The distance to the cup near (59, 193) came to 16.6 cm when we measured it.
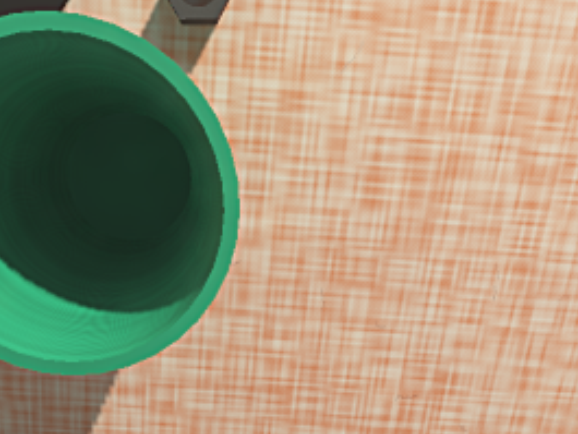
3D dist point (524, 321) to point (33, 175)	15.9 cm.
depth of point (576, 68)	19.2 cm.
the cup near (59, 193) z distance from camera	16.6 cm.
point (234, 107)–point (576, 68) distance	10 cm.
